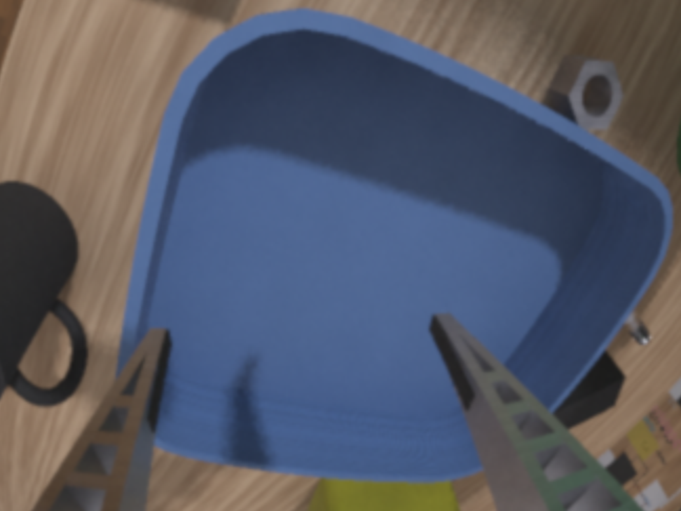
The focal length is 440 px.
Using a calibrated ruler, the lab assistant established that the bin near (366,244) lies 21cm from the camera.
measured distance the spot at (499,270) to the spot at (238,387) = 16cm
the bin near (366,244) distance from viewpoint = 21cm
